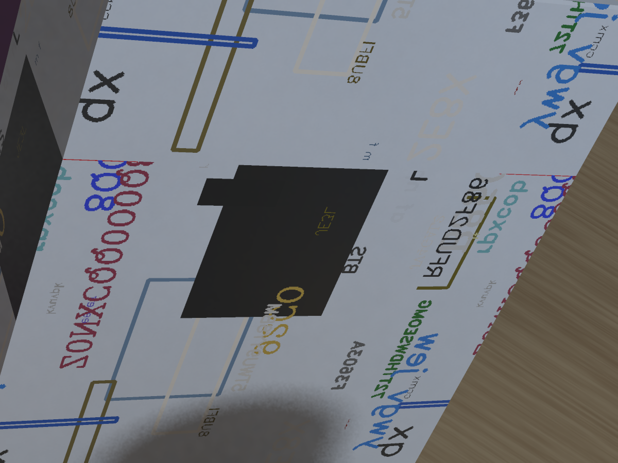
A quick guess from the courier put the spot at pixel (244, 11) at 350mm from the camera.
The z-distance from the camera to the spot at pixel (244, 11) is 342mm.
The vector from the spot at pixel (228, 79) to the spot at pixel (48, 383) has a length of 107mm.
